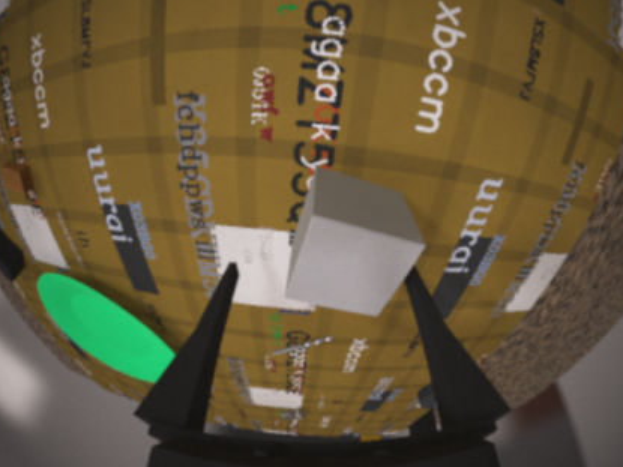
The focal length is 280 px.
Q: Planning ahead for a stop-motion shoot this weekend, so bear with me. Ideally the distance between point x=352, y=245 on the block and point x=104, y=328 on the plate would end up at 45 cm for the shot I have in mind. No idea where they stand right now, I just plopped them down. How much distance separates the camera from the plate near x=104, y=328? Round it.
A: 28 cm.
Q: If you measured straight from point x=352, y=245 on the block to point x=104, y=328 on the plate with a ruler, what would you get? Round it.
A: They're about 35 cm apart.
